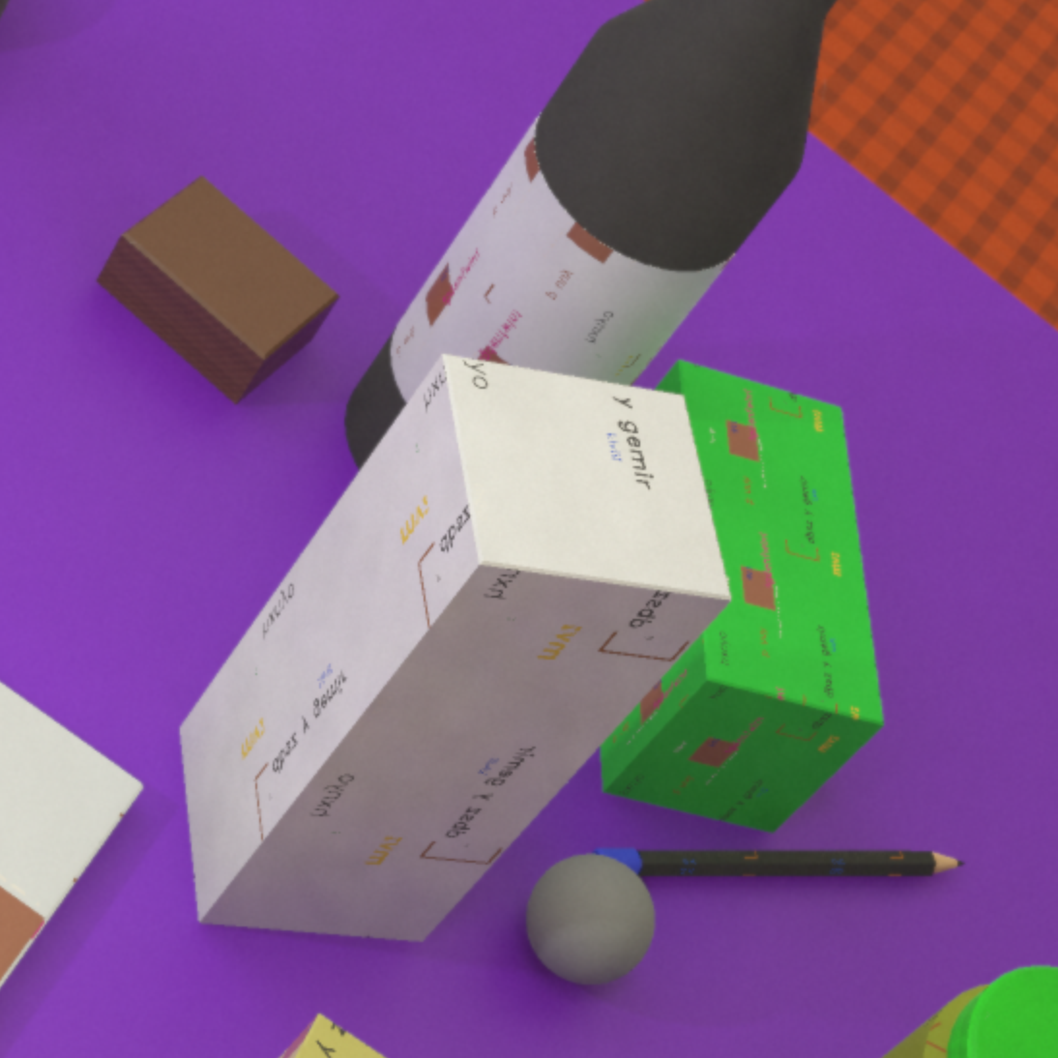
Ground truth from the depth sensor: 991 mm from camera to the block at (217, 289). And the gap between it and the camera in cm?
99.1 centimeters.
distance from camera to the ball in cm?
88.6 centimeters.
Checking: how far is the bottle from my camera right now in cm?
87.1 centimeters.
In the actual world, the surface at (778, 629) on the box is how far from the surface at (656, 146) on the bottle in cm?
17.1 centimeters.
